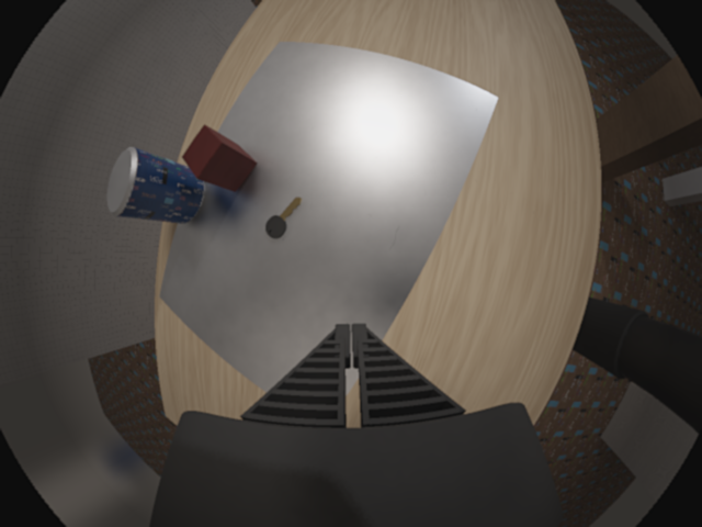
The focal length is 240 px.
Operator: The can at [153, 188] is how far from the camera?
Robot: 17.5 cm
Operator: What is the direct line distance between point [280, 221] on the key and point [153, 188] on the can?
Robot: 14.2 cm
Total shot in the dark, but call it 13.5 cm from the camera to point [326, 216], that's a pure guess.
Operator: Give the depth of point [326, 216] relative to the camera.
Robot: 22.2 cm
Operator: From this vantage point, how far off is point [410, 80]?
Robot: 19.9 cm
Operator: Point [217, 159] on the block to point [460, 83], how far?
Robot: 25.8 cm
